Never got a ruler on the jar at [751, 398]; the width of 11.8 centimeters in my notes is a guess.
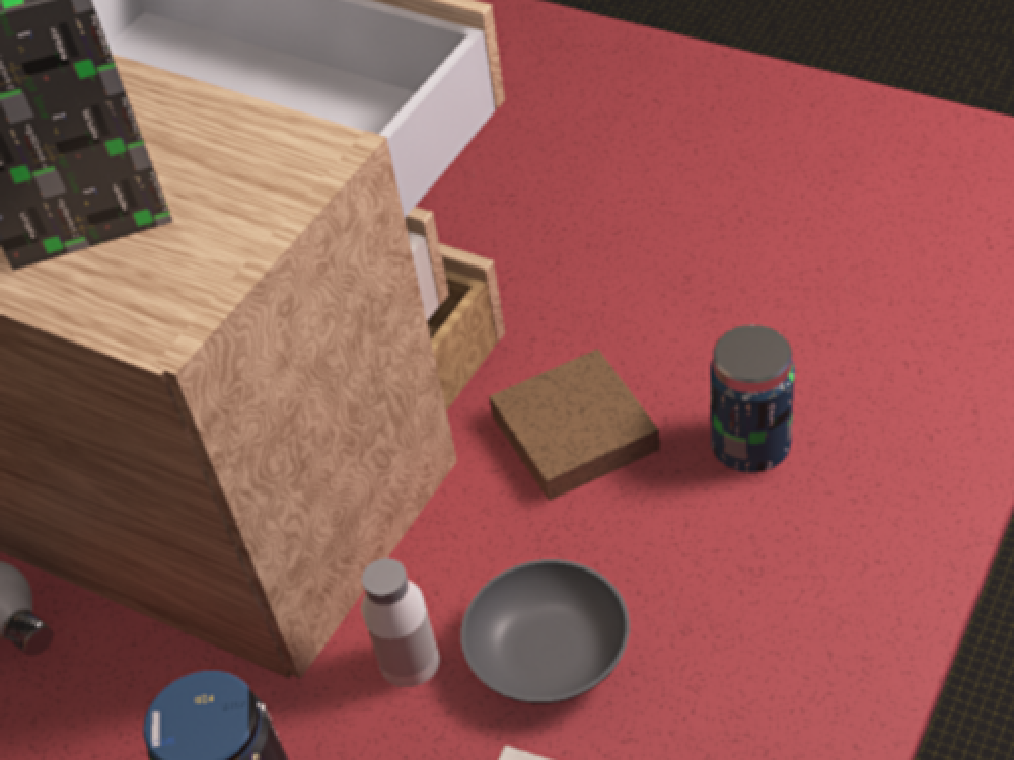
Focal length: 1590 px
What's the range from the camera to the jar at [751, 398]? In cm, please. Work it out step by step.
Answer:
Real size ≈ 6.2 cm
Edges: (710, 398), (791, 398)
Size in pixels = 791 − 710 = 81 px
Distance = focal length × real size / size in pixels = 1590 × 6.2 / 81 = 121.7 cm
